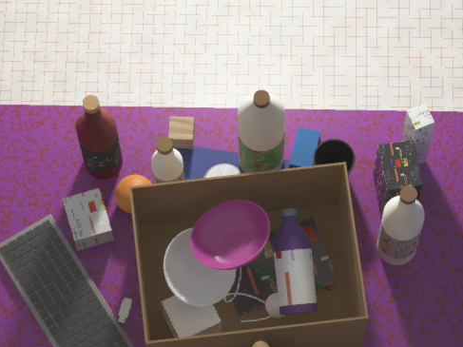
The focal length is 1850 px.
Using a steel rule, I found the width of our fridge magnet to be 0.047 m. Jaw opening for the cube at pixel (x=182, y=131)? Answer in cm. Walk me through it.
Distance from the camera ≈ 361.3 cm
Edge pixels: (169, 131), (194, 133)
Span in pixels = √((194 - 169)² + (133 - 131)²) = 25 px
Real span = distance from the camera · span in pixels / focal length = 361.3 · 25 / 1850 = 4.9 cm
